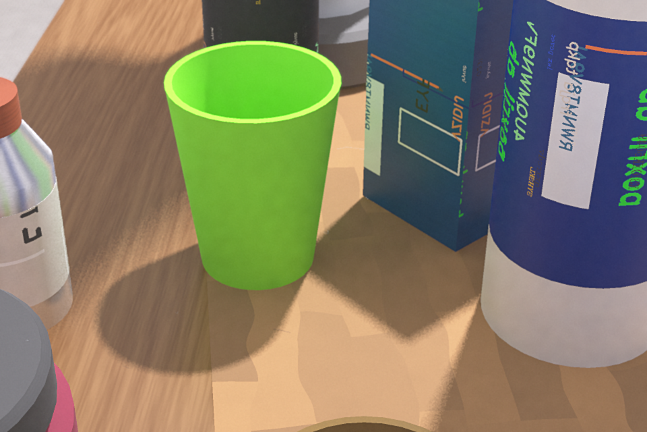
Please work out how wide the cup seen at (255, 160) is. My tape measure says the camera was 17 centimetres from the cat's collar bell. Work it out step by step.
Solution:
Distance from the camera ≈ 47.3 cm
Endpoints: (185, 179), (330, 148)
Span in pixels = √((330 - 185)² + (179 - 148)²) = 148 px
Focal length ≈ 1140 px
True span = distance from the camera × span in pixels / focal length = 47.3 × 148 / 1140 = 6.1 cm
